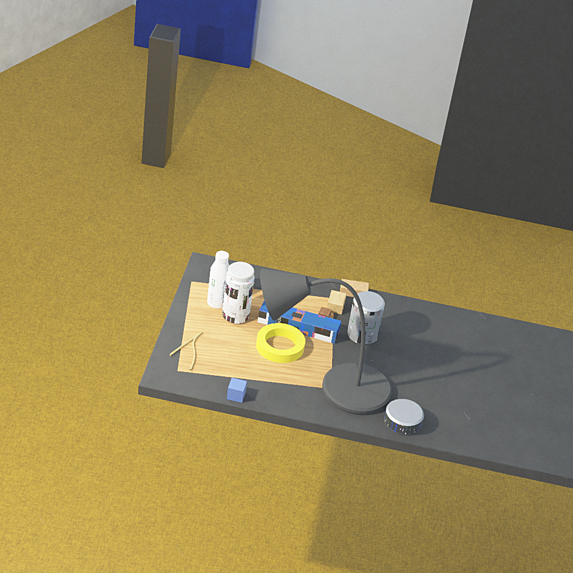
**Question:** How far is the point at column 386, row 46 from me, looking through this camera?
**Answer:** 5.66m.

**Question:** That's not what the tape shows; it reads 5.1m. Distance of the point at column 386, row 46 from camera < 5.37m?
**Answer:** Yes.

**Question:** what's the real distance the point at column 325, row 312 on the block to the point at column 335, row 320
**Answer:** 0.05m.

